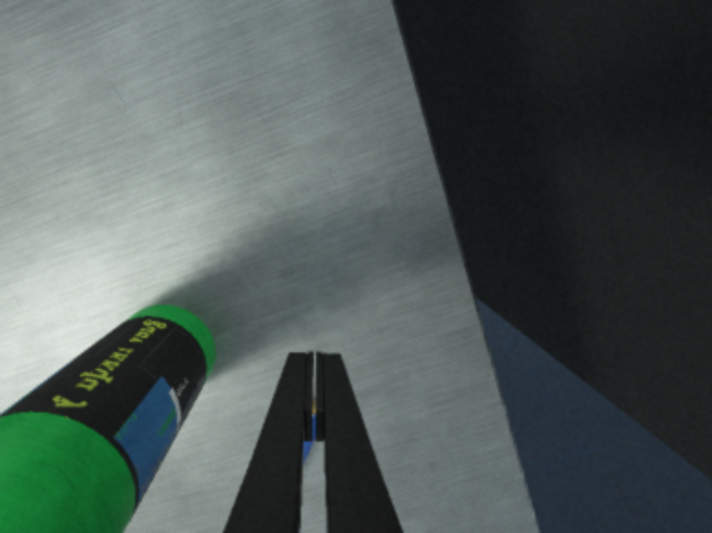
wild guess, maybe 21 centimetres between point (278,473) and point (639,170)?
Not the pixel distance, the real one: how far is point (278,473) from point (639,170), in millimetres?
262
